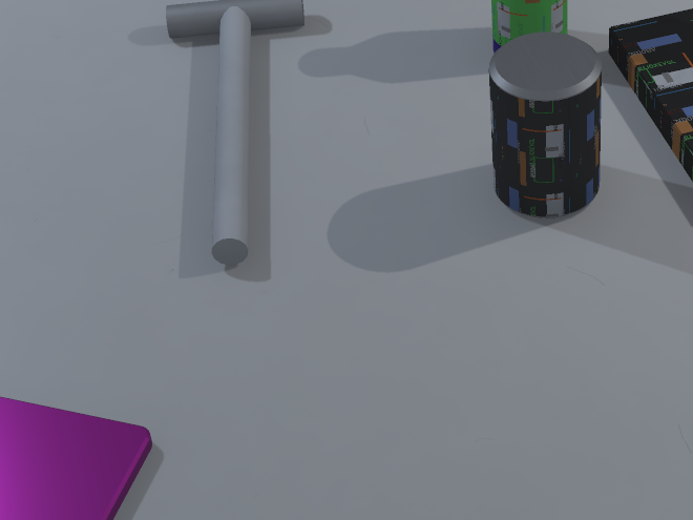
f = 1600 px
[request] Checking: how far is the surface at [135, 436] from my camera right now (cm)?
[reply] 97.7 cm.
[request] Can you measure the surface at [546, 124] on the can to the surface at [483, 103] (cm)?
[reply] 16.6 cm.
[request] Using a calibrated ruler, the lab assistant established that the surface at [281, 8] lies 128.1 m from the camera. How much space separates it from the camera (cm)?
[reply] 128.1 m can't be right. It looks like about 128.1 cm.
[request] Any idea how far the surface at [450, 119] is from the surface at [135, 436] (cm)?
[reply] 36.6 cm.
